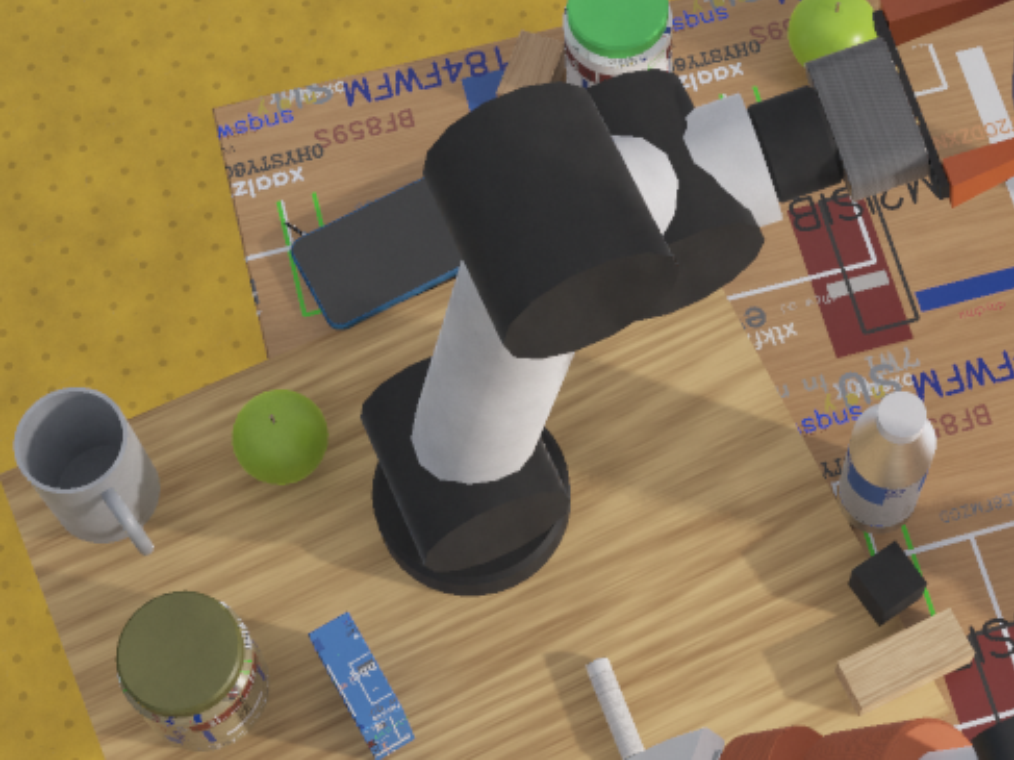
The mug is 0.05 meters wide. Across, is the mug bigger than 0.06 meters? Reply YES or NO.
NO

